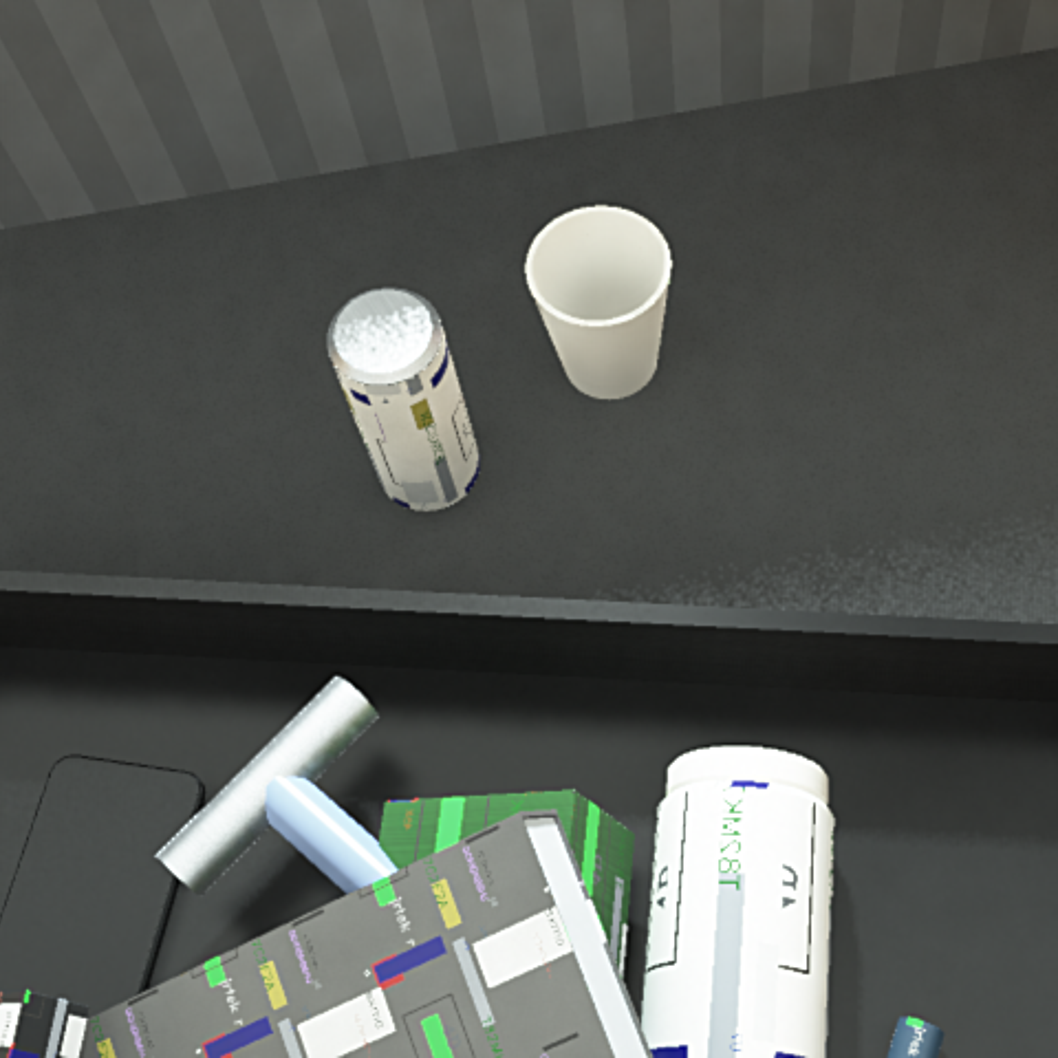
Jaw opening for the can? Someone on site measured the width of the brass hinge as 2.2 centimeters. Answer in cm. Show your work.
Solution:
Depth ≈ 80.5 cm
Edges: (355, 416), (457, 382)
Size in the image = √((457 - 355)² + (416 - 382)²) = 108 px
Focal length ≈ 1700 px
Real size = depth · size in the image / focal length = 80.5 · 108 / 1700 = 5.1 cm
